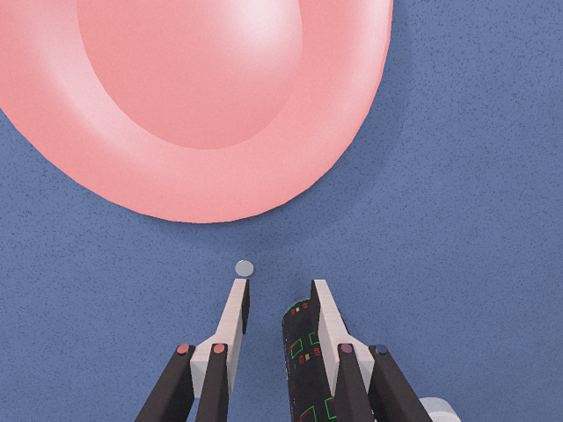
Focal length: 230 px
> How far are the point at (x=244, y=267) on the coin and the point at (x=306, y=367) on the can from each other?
Roughly 9.8 centimetres
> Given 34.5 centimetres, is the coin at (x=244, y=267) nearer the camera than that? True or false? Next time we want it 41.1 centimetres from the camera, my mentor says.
True
